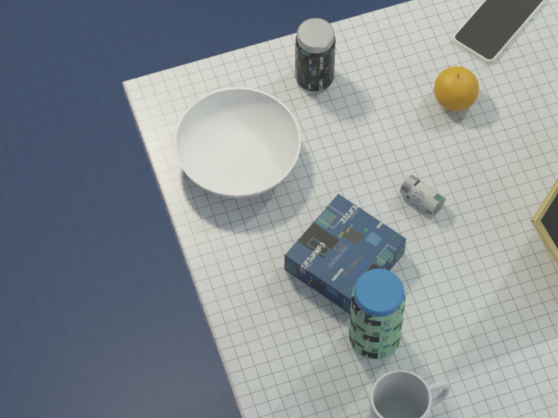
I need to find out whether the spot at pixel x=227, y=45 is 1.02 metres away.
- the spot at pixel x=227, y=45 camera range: 4.01 metres
